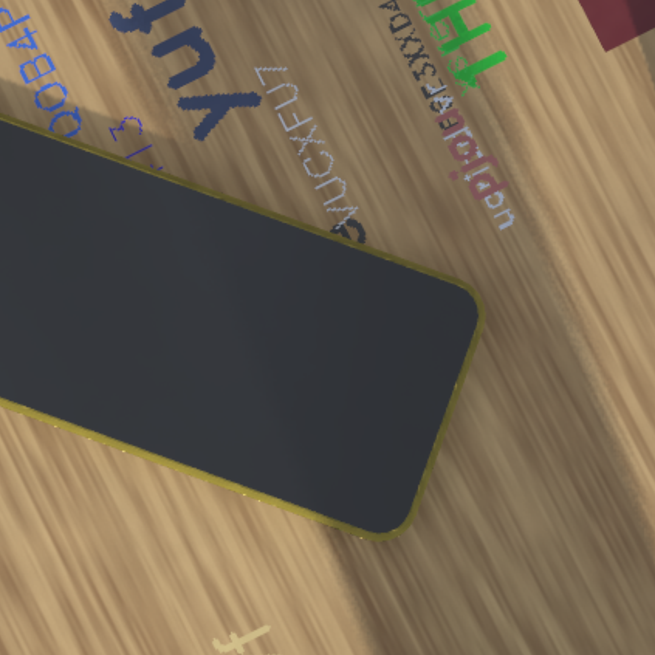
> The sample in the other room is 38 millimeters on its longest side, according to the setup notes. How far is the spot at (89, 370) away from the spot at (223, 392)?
Approximately 36 millimeters.
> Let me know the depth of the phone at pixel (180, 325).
Approximately 812 millimeters.
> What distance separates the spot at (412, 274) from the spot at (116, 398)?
Approximately 84 millimeters.
